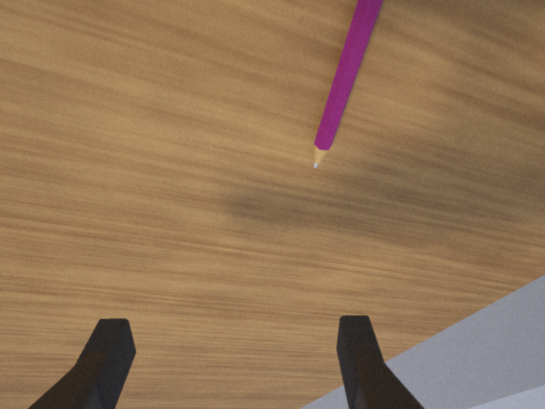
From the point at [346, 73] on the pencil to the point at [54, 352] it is 340mm.
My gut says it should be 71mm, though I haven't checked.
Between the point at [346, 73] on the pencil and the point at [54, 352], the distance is 340mm.
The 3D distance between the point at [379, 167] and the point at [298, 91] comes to 59mm.
